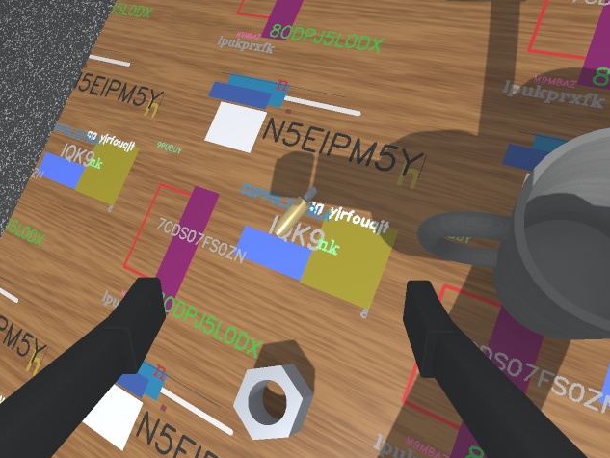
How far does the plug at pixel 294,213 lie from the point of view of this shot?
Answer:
284 mm
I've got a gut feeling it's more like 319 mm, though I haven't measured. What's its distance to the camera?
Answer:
284 mm
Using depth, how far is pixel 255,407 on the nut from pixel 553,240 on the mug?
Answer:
196 mm
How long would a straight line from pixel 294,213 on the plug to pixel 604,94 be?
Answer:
195 mm
